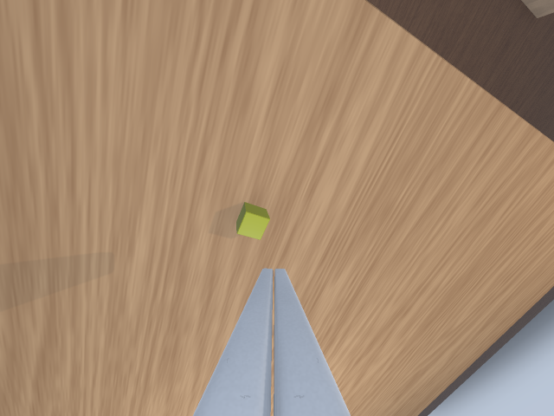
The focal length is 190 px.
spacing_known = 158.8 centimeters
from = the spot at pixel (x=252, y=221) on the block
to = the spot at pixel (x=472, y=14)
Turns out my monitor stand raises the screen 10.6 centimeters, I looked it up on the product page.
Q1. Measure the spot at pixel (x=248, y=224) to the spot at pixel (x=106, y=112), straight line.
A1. 12.8 centimeters

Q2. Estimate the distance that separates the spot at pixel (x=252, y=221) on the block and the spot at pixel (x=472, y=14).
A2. 158.8 centimeters

